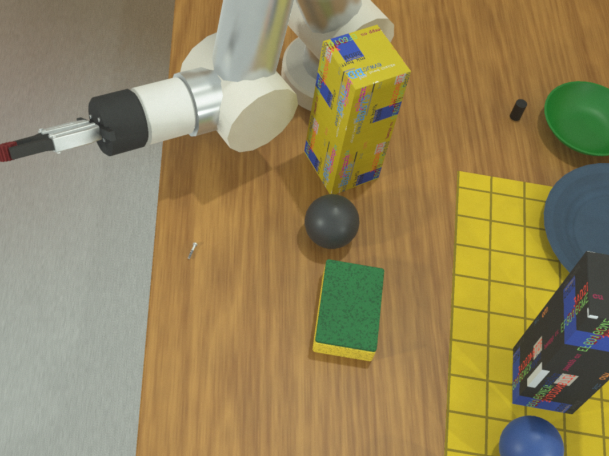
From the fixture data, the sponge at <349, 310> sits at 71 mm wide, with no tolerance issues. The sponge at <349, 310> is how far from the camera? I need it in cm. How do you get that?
Real size = 7.1 cm (from the question)
Endpoints: (319, 306), (380, 314)
Size in the image = √((380 - 319)² + (314 - 306)²) = 62 px
Focal length ≈ 860 px
Depth = focal length · real size / size in the image = 860 · 7.1 / 62 = 98.5 cm
